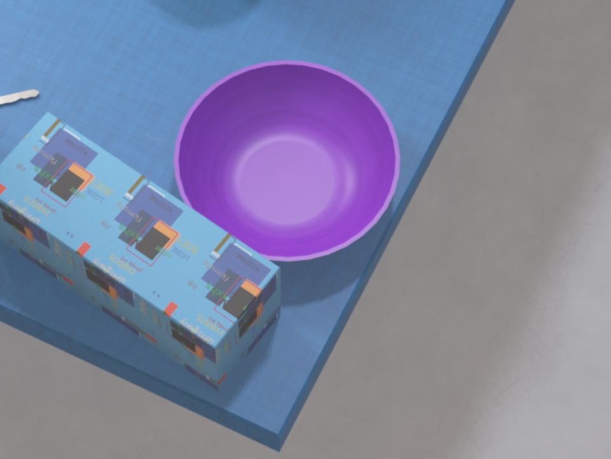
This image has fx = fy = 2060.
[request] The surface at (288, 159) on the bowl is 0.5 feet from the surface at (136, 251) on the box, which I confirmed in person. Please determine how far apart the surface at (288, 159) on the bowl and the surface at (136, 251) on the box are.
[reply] No need to estimate: it's 0.5 feet.
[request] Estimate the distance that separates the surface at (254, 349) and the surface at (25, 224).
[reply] Straight line: 0.5 feet.
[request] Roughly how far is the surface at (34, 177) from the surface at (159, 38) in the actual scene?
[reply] It comes to 0.6 feet.
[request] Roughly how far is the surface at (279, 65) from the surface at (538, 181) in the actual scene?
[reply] 2.6 feet
